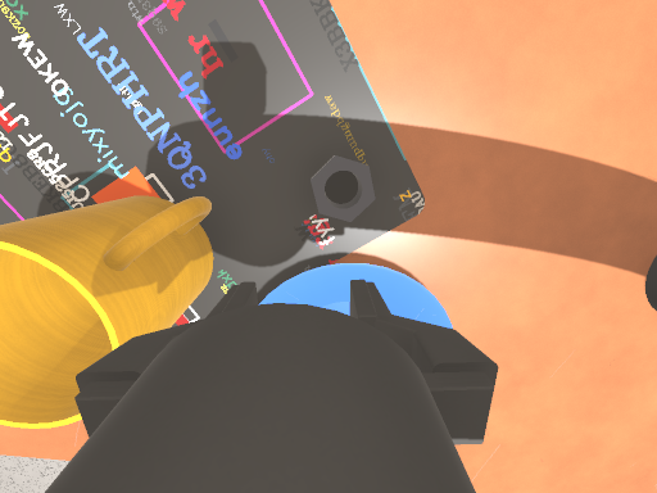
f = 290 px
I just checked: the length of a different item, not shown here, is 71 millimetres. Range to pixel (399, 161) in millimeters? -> Roughly 201 millimetres.
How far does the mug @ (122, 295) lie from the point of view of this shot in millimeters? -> About 122 millimetres.
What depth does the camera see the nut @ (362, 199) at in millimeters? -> Its depth is about 188 millimetres.
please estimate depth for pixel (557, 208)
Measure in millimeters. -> It's roughly 216 millimetres from the lens.
